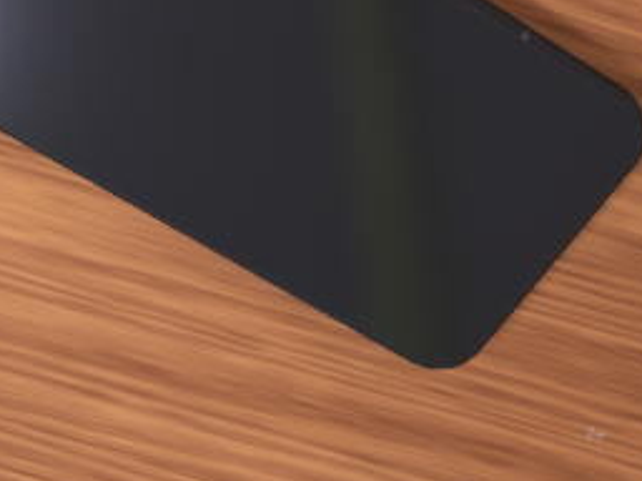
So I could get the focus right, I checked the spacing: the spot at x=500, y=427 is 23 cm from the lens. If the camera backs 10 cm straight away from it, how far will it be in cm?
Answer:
It works out to 33 cm.
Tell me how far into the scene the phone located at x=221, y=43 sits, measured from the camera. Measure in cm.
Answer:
Depth: 19.1 cm.
